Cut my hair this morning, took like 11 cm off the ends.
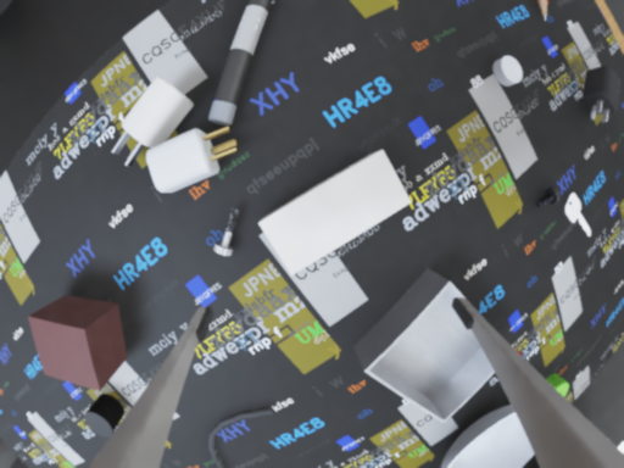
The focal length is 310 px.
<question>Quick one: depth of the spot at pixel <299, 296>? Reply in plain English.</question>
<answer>19.6 cm or so.</answer>
